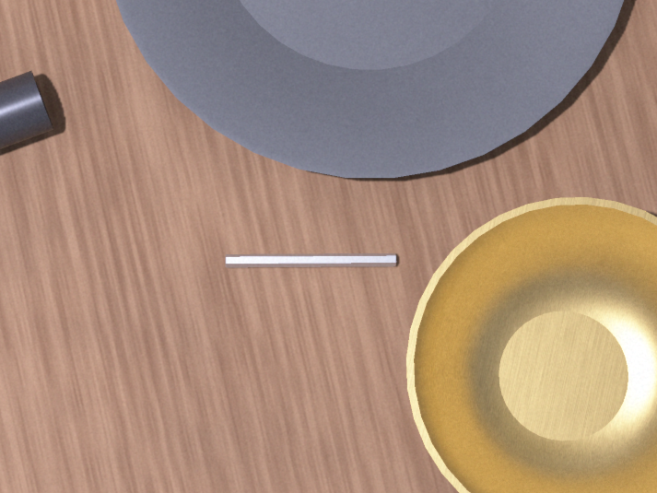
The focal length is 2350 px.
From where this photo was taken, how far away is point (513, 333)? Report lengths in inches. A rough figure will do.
39
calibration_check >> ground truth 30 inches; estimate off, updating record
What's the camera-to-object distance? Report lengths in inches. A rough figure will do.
30
